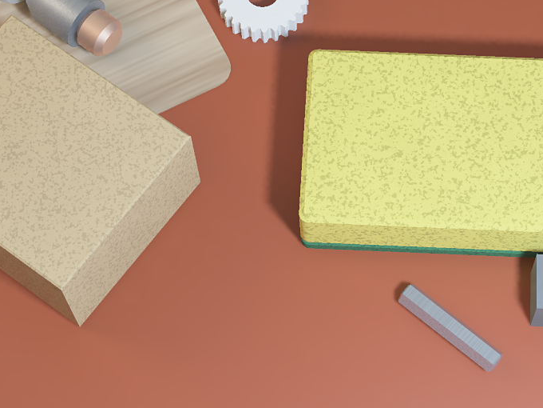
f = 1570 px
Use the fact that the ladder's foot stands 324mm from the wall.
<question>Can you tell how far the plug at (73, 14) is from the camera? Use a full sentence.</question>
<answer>Measured from the camera, the plug at (73, 14) is 643mm away.</answer>
